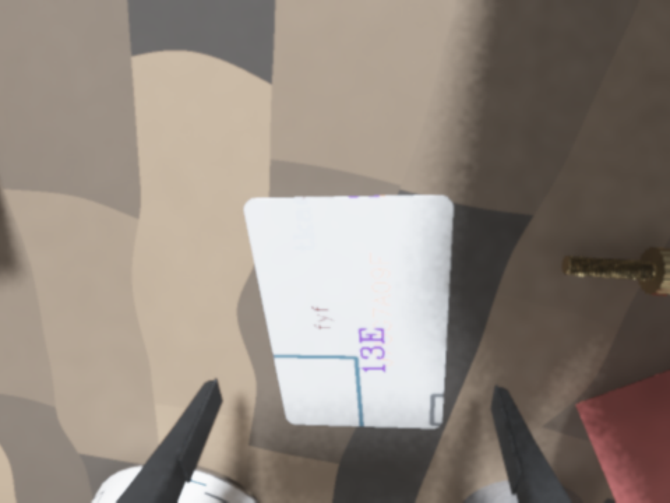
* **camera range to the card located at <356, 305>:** 12.9 centimetres
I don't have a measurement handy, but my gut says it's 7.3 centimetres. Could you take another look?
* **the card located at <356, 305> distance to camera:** 12.9 centimetres
